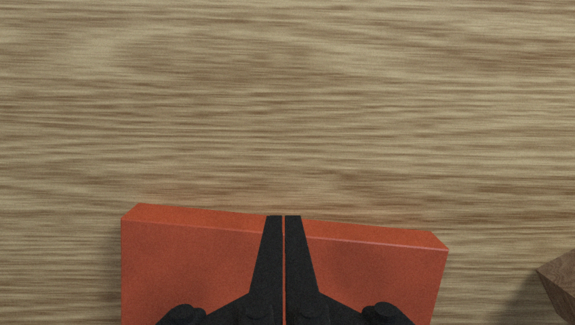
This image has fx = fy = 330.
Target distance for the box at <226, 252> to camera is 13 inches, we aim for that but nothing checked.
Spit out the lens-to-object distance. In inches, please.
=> That's 7.2 inches.
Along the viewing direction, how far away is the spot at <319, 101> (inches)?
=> The spot at <319, 101> sits about 7.4 inches away.
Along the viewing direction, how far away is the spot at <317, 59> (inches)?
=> Roughly 7.2 inches from the viewpoint.
